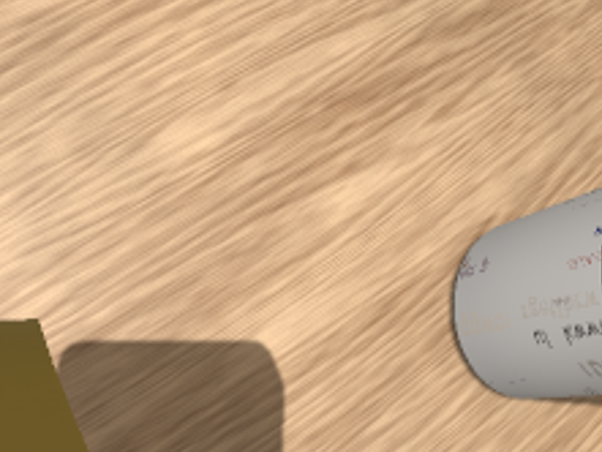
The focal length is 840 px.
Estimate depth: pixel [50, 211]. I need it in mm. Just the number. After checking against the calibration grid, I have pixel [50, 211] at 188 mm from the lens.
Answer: 188
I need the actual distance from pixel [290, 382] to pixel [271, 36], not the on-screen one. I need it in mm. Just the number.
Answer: 89
